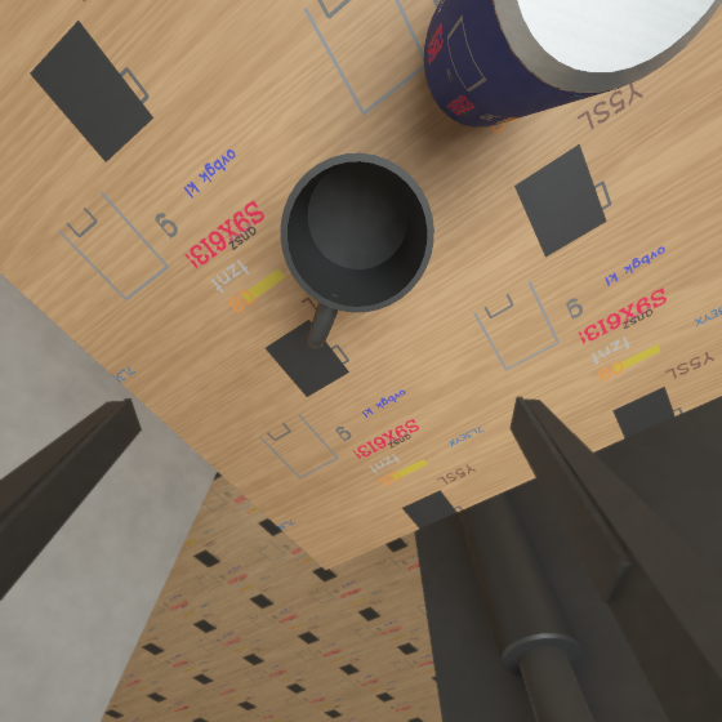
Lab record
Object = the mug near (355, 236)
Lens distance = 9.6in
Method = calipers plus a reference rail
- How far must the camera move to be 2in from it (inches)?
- 7.6in
